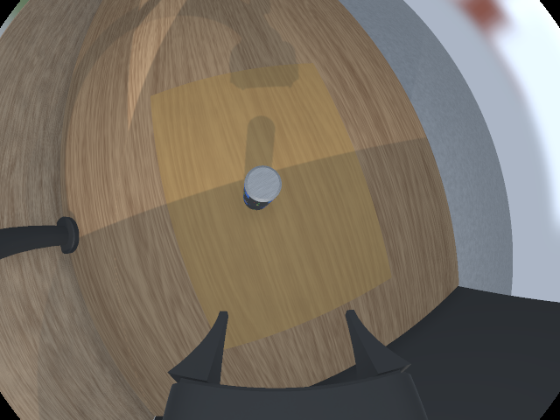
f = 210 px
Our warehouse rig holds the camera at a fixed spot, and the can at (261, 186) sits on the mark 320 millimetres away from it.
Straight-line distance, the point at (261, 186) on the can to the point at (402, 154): 509 millimetres.
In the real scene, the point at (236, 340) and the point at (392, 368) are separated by 455 millimetres, point to point.
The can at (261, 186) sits 320 millimetres from the camera.
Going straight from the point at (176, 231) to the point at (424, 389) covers 719 millimetres.
